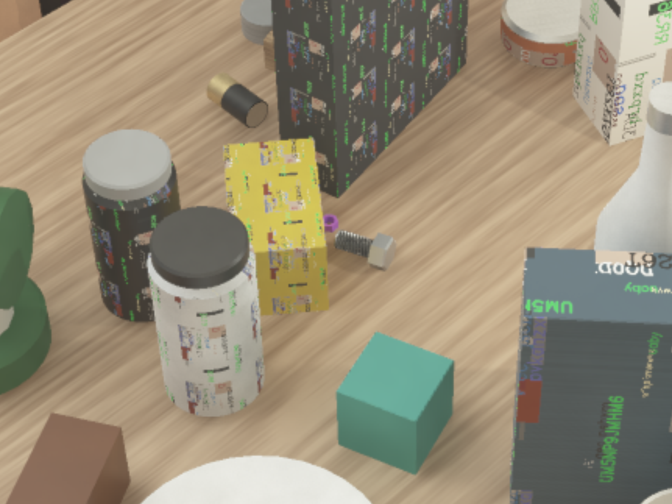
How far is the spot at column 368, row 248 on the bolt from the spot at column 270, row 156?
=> about 10.3 centimetres
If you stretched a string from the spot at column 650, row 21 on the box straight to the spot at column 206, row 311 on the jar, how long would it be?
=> about 44.2 centimetres
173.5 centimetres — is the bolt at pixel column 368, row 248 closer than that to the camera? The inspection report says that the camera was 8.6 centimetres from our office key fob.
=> yes
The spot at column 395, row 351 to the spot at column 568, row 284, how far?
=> about 20 centimetres
